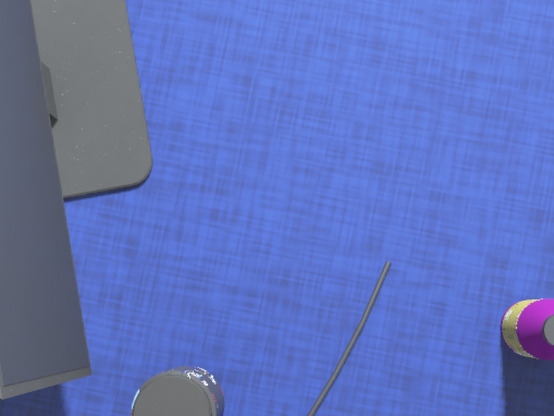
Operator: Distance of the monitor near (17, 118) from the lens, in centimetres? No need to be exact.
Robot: 112 cm
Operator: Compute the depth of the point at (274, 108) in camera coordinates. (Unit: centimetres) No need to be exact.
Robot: 139 cm
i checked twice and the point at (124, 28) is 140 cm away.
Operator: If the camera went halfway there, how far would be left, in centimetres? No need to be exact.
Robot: 70 cm
